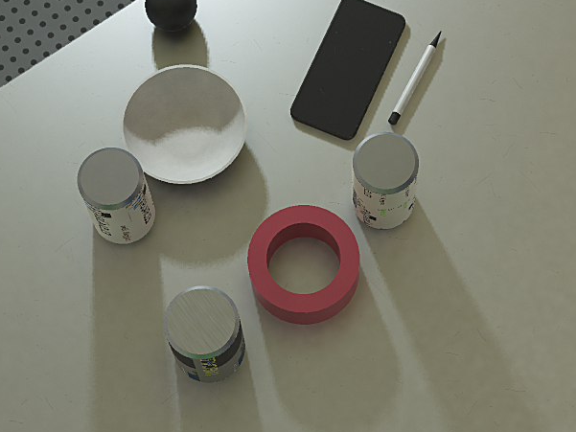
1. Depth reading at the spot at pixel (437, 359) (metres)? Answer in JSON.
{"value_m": 1.79}
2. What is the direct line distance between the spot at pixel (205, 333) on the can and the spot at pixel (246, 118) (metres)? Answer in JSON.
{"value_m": 0.26}
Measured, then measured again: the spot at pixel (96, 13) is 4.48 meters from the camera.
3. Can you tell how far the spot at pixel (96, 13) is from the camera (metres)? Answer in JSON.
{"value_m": 4.48}
